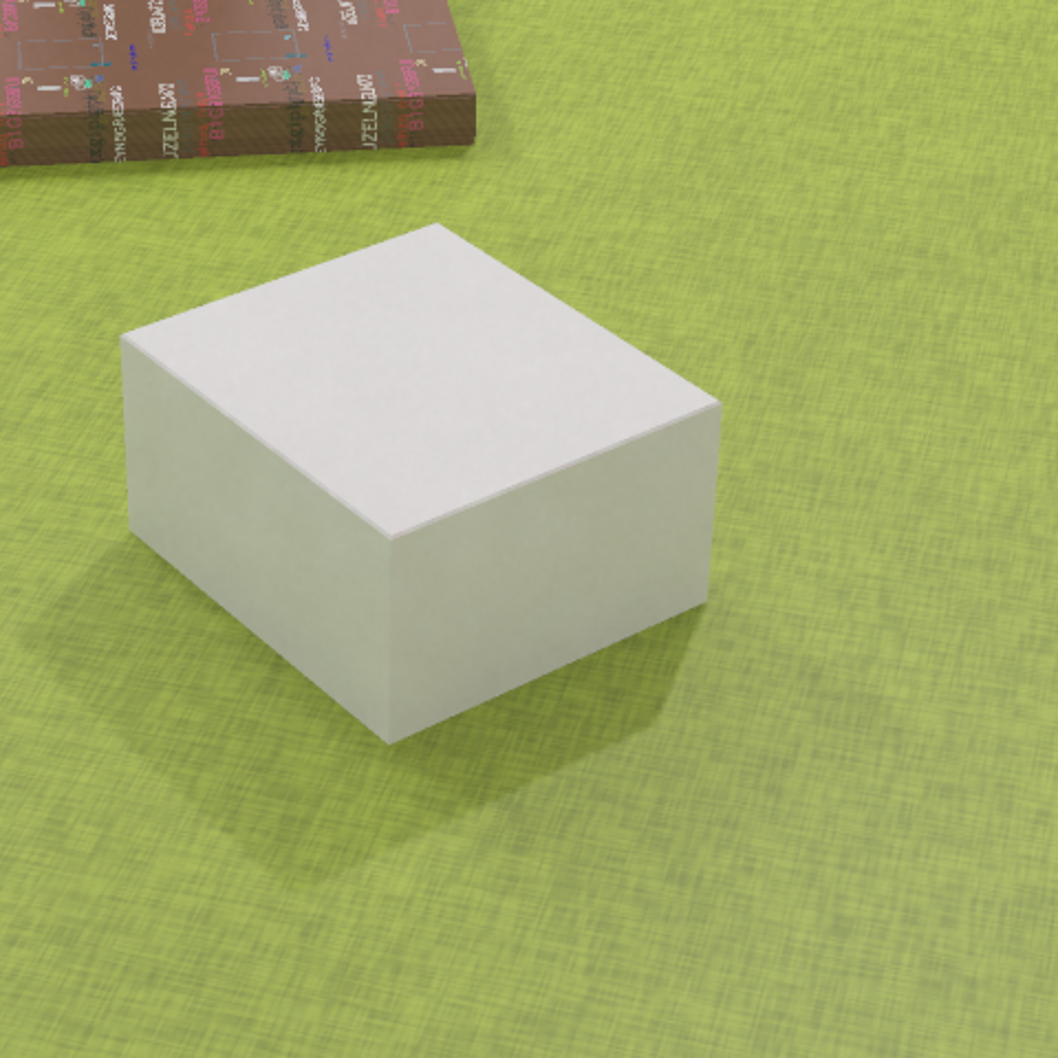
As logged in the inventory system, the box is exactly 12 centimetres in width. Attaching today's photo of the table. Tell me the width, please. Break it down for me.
Physical size = 12.0 cm (from the question)
Answer: 12.0 cm
